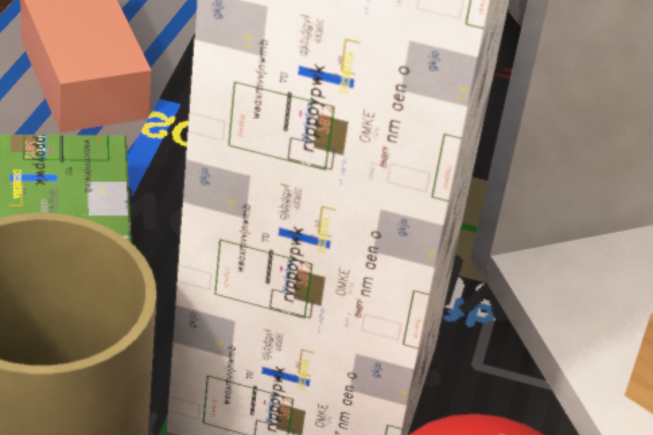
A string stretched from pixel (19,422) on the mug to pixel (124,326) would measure 5.8 centimeters.
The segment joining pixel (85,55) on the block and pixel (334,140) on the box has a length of 22.6 centimeters.
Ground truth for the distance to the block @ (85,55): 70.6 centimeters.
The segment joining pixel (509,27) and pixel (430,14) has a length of 32.2 centimeters.
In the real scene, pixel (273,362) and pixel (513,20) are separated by 27.5 centimeters, point to point.
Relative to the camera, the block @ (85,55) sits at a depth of 70.6 centimeters.
